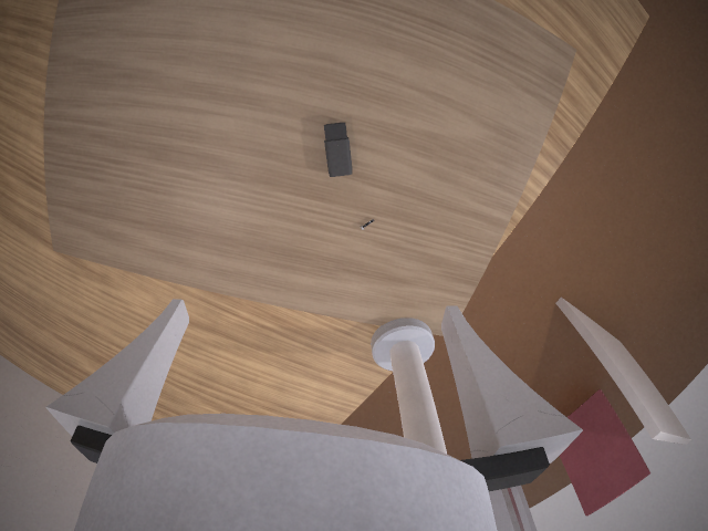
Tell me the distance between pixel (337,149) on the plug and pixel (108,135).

approx. 10.6 inches

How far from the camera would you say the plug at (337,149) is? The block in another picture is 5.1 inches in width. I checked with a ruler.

approx. 12.9 inches

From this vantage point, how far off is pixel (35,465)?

approx. 15.1 inches

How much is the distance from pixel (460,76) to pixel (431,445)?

approx. 14.7 inches

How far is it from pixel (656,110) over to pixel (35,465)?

approx. 92.3 inches

